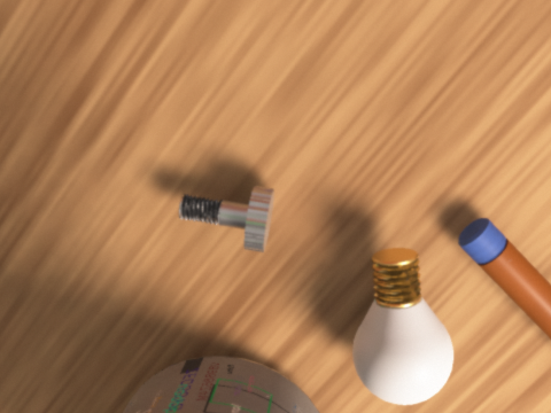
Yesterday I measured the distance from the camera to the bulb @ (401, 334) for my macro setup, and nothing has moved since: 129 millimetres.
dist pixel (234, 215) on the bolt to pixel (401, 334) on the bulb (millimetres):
46
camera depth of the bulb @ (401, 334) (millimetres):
129
